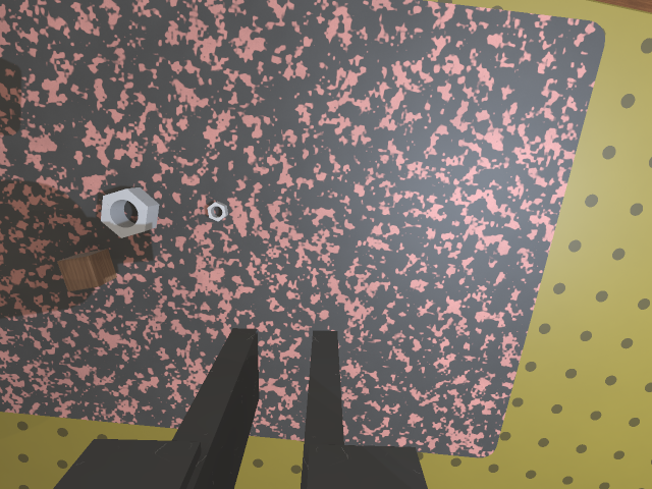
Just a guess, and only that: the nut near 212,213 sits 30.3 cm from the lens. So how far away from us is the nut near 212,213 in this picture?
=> approximately 25.2 cm
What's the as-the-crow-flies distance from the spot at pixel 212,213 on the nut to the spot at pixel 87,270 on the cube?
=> approximately 9.8 cm
